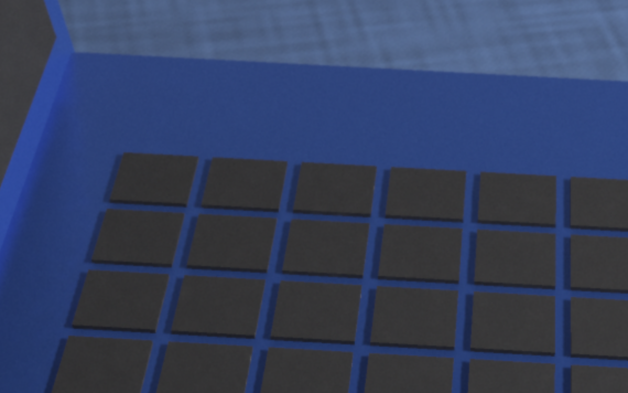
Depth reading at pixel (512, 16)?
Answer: Depth: 477 millimetres.
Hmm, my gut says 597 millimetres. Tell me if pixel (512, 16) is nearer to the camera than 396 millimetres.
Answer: no
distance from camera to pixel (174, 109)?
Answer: The depth is 427 millimetres.
